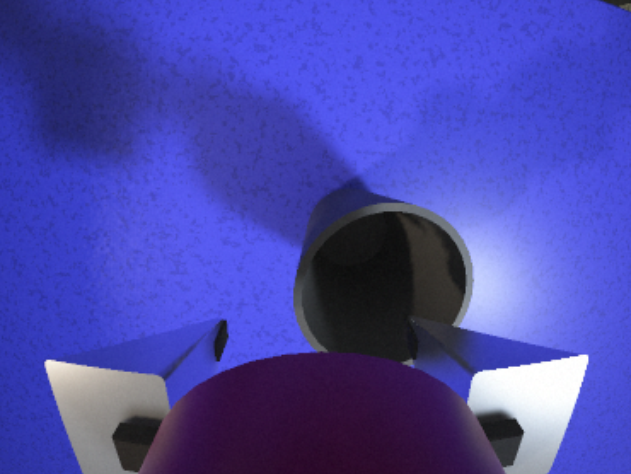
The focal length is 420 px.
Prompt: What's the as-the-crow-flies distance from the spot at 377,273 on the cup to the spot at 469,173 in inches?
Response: 3.1 in.

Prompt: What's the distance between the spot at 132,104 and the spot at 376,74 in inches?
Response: 5.3 in.

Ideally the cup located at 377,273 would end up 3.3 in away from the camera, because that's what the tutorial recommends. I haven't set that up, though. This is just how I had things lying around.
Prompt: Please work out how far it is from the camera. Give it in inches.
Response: 8.7 in.

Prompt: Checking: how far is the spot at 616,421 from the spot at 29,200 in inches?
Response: 20 in.

